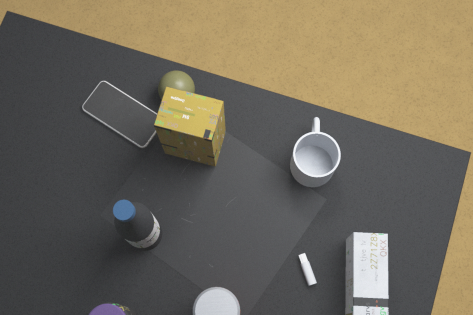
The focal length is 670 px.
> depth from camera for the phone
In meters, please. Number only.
1.237
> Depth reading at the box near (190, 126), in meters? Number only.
1.061
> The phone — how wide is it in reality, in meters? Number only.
0.069
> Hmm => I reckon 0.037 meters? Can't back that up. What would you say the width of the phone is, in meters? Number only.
0.069
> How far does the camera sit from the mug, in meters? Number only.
1.217
